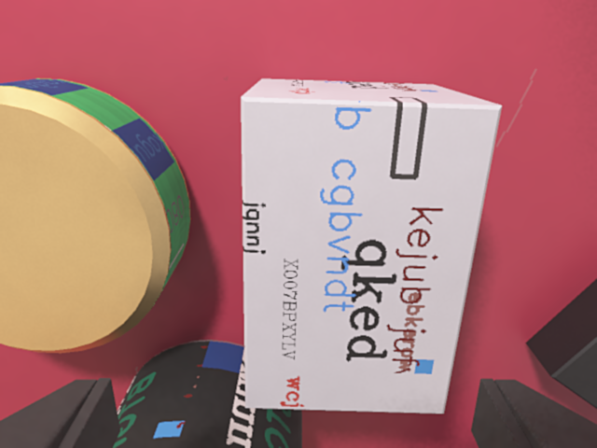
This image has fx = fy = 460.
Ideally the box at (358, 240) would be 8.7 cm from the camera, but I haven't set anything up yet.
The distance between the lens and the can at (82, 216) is 12.9 cm.
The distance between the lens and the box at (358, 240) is 10.8 cm.
